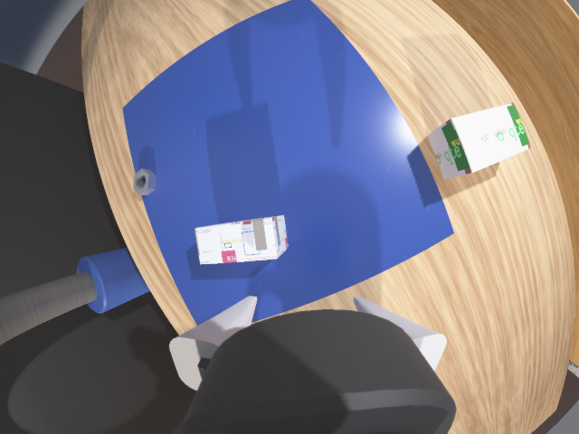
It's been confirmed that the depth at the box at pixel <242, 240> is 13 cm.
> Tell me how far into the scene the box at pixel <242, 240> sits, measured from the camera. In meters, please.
0.13 meters
